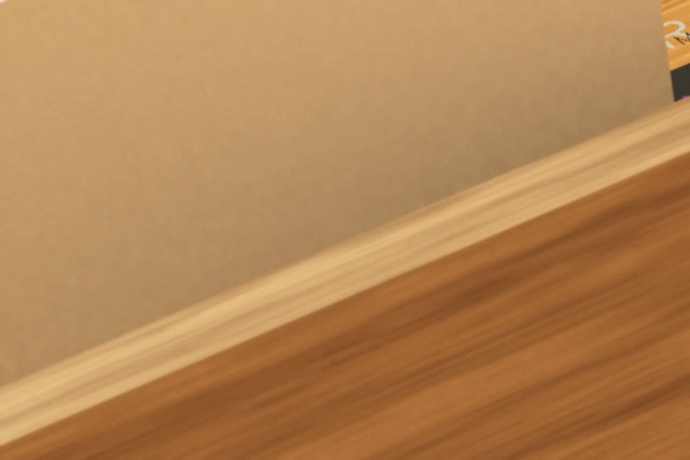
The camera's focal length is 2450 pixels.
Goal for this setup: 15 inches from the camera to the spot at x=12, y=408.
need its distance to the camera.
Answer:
approximately 20 inches
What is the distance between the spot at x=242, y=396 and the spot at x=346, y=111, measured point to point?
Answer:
approximately 4 inches
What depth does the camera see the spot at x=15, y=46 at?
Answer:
approximately 23 inches
